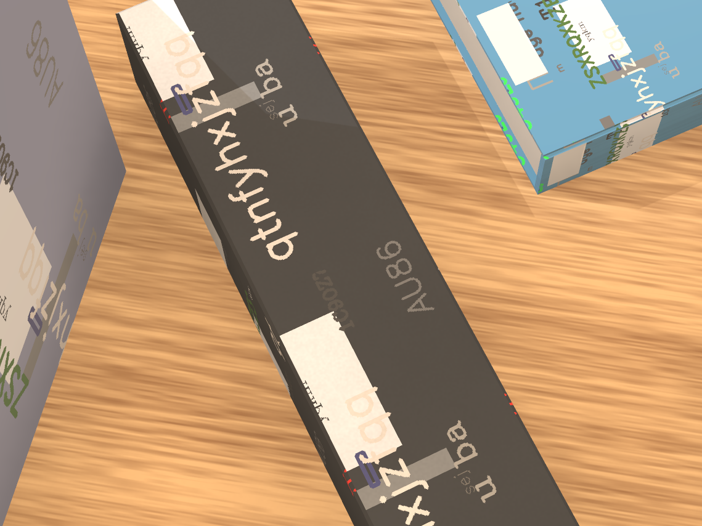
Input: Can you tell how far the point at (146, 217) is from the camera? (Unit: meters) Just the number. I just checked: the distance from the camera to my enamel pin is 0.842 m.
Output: 0.409
